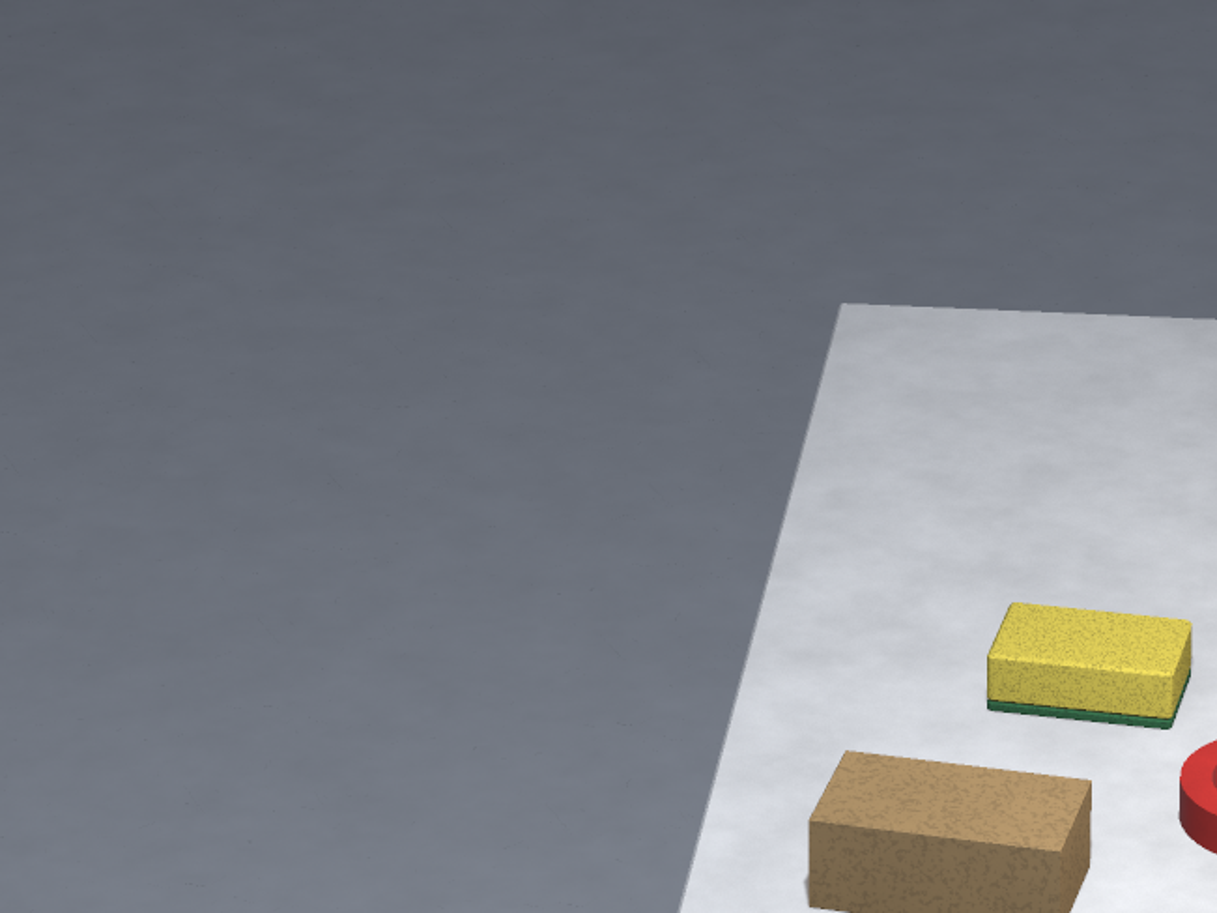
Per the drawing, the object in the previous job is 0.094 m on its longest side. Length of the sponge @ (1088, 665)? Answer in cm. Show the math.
Depth: about 314.0 cm
Edge pixels: (987, 655), (1190, 676)
Size in pixels = sqrt((1190 - 987)^2 + (676 - 655)^2) = 204 px
Focal length: about 5540 px
Physical size = depth * size in pixels / focal length = 314.0 * 204 / 5540 = 11.6 cm
